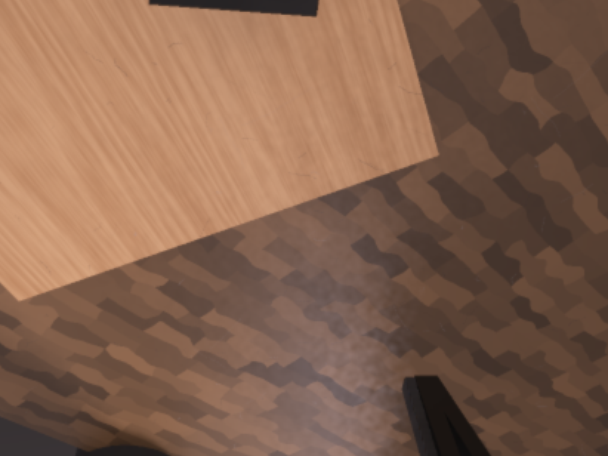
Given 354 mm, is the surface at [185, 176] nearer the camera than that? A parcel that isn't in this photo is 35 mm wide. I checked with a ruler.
yes
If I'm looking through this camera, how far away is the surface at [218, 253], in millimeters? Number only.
328
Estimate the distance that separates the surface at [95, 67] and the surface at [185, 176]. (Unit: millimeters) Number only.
69
